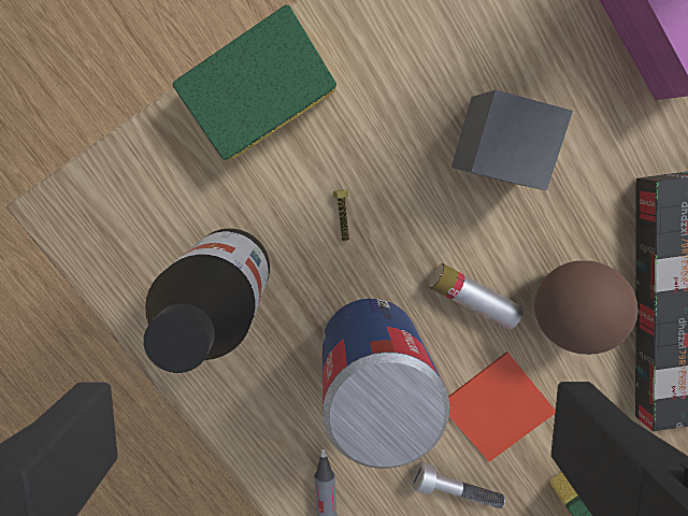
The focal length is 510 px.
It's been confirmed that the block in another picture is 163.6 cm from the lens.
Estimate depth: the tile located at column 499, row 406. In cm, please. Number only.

41.2

